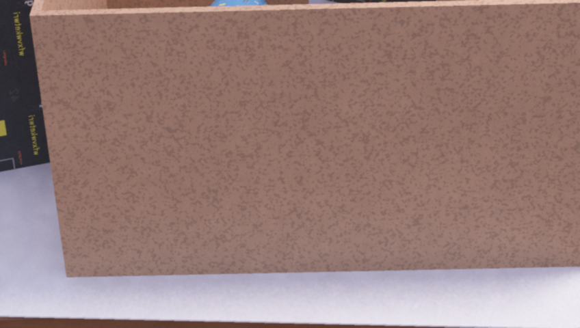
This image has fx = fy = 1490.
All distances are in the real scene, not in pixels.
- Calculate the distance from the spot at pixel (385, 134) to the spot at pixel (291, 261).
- Around 130mm
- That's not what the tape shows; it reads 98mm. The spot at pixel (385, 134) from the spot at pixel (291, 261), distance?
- 98mm
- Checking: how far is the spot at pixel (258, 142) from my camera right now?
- Around 787mm
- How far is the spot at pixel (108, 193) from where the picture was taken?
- Around 805mm
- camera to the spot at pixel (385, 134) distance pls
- Around 784mm
